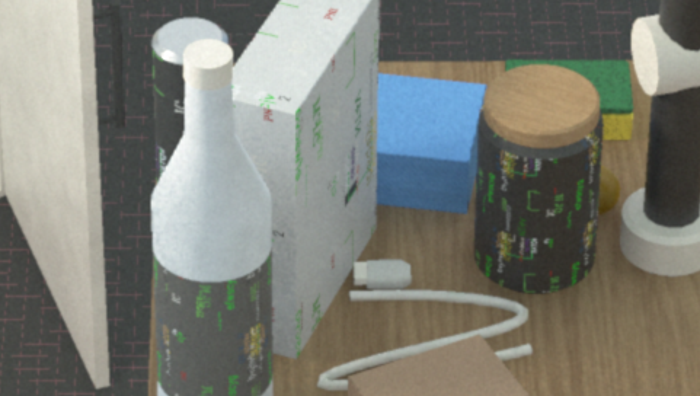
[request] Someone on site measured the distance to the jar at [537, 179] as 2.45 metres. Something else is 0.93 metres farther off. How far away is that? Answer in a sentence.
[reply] That would be 3.38 metres.
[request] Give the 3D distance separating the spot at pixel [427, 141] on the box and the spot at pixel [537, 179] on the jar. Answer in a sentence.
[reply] I get 0.15 metres.
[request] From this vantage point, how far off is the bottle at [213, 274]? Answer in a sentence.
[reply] The depth is 2.29 metres.
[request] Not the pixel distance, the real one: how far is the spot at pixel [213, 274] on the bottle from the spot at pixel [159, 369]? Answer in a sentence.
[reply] It comes to 0.11 metres.
